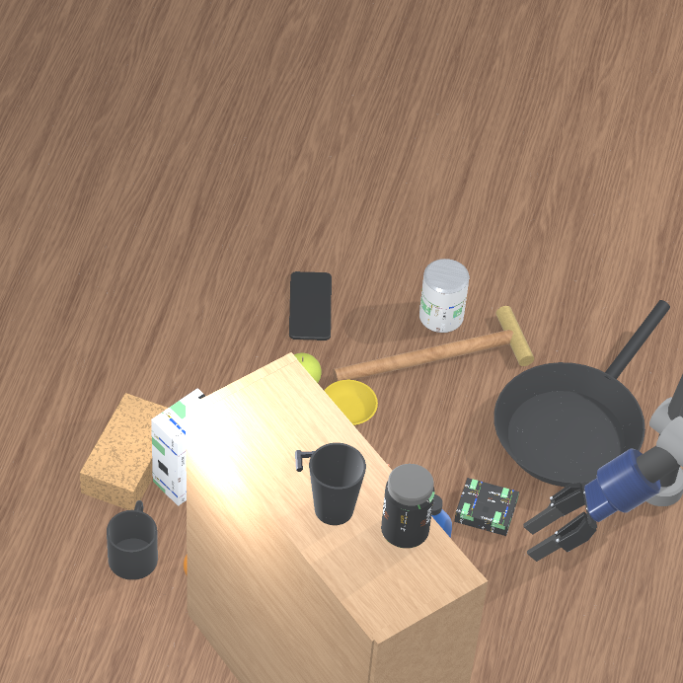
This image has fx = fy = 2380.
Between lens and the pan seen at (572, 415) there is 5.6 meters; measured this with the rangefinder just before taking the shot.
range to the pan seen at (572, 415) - 5.6 meters.
